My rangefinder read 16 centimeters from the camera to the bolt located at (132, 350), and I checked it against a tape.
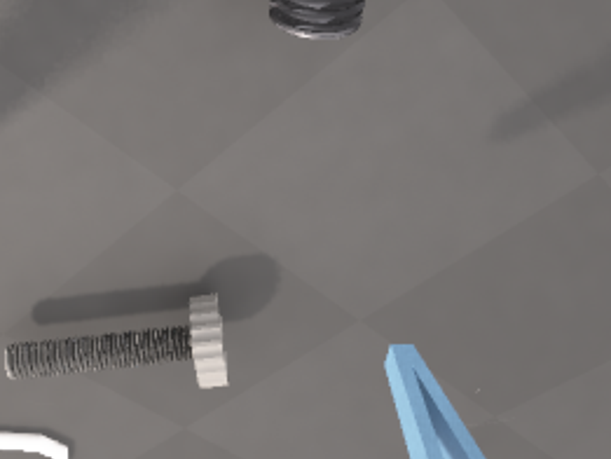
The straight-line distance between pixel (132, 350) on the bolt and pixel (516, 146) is 9 centimeters.
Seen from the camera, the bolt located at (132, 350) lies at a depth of 16 centimeters.
